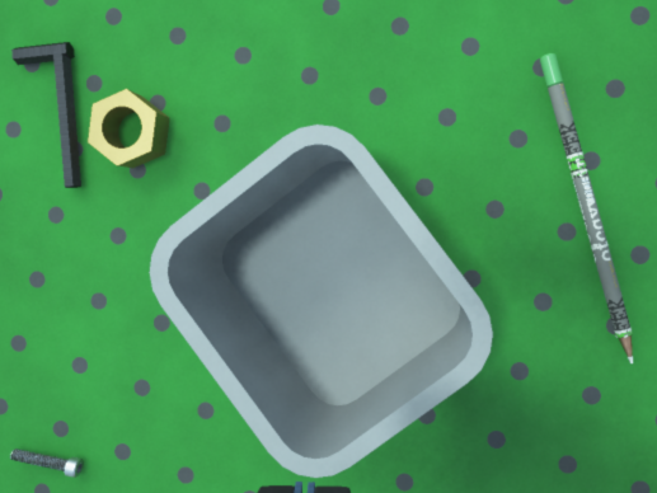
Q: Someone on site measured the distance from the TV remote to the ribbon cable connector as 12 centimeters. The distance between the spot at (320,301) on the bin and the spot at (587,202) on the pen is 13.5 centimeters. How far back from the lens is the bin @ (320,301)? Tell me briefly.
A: The camera is 30.3 centimeters from the bin @ (320,301).
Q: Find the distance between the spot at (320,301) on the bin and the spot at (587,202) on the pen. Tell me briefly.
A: The answer is 13.5 centimeters.
